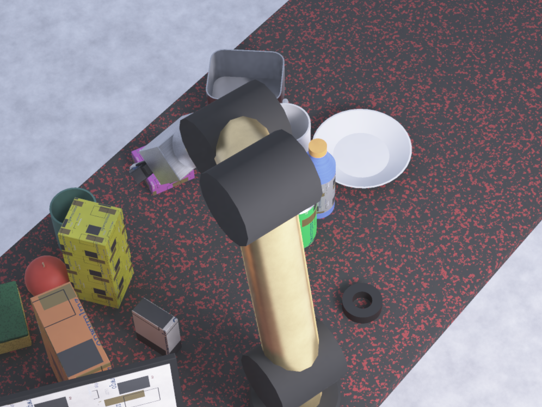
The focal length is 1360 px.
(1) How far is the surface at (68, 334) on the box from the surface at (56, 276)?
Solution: approx. 0.25 m
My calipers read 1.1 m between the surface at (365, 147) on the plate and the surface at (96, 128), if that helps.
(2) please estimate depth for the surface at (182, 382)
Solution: approx. 2.01 m
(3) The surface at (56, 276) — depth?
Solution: approx. 2.06 m
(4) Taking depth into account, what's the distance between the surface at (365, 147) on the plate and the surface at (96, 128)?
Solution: 1.1 m
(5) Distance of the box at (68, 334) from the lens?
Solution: approx. 1.84 m
